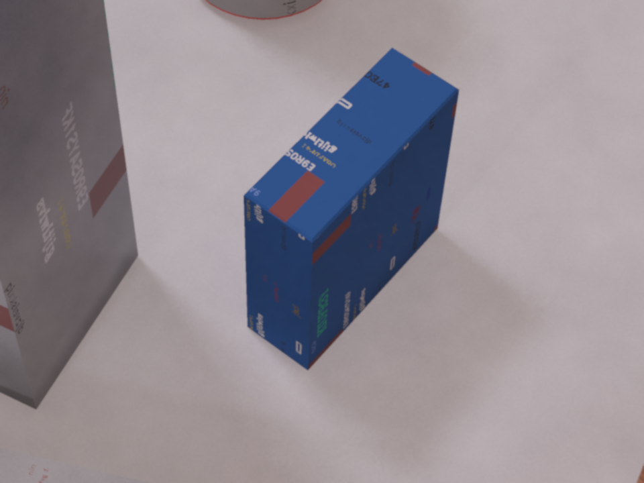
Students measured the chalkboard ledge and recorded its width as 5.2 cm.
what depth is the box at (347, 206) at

50.8 cm

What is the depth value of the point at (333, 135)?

52.1 cm

